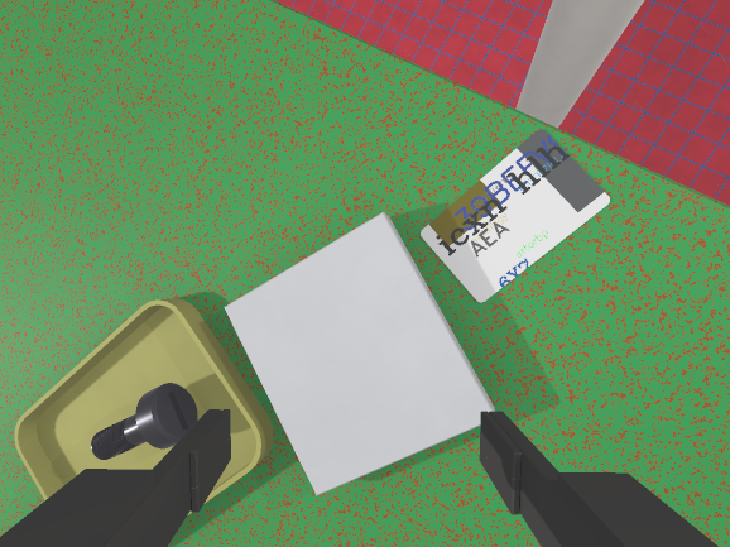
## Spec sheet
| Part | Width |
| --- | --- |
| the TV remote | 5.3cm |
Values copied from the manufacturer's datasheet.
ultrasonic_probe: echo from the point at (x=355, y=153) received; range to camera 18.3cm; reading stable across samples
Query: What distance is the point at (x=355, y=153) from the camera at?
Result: 18.3cm
